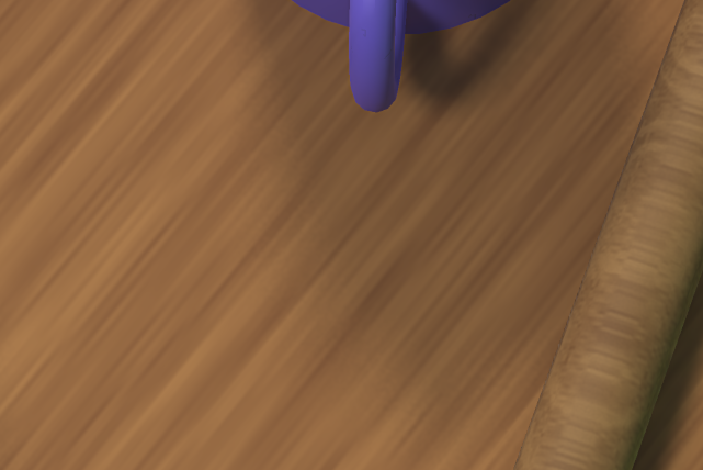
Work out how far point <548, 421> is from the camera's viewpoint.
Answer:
I'd estimate 89.4 cm.
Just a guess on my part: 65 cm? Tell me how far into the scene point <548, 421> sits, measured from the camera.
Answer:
About 89.4 cm.
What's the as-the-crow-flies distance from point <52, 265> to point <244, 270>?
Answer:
The distance is about 4.4 cm.
